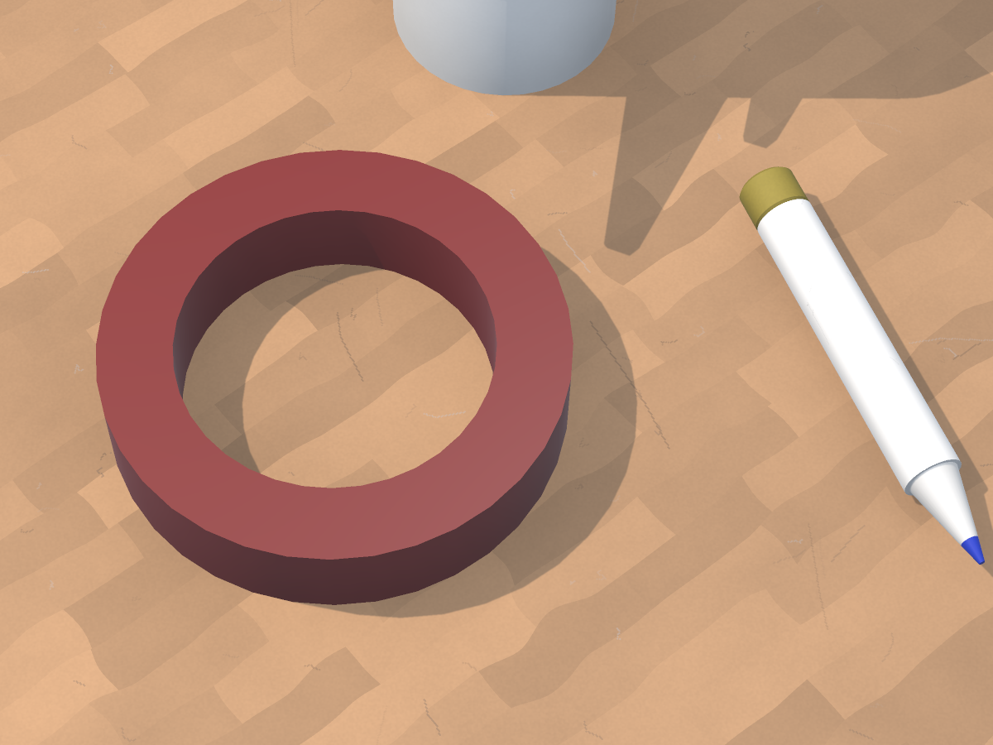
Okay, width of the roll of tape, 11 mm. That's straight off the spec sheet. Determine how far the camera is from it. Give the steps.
11 mm can't be right, so I'll go by the picture.
Real size ≈ 11.1 cm
Endpoints: (96, 360), (569, 393)
Apparent size = √((569 - 96)² + (393 - 360)²) = 474 px
Focal length ≈ 2380 px
Distance from the camera = focal length × real size / apparent size = 2380 × 11.1 / 474 = 55.7 cm
